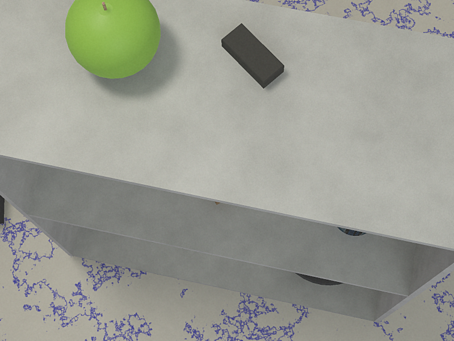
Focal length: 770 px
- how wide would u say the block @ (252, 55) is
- Approx. 0.027 m.
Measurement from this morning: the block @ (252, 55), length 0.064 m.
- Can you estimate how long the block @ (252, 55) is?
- 0.064 m.
